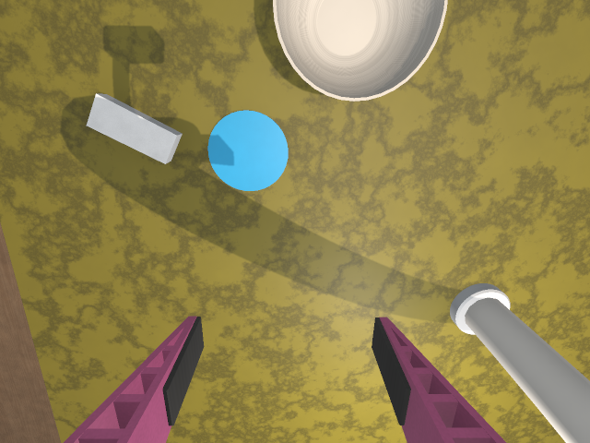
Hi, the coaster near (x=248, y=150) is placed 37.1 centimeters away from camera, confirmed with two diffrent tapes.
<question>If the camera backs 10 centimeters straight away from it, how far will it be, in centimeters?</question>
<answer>47.1 centimeters</answer>
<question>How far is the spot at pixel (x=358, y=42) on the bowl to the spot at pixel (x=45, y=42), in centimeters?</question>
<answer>34 centimeters</answer>
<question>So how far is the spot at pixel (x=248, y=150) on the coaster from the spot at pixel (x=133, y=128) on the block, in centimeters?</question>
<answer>13.1 centimeters</answer>
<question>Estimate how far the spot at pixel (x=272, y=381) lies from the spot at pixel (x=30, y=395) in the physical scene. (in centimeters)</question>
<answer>198.8 centimeters</answer>
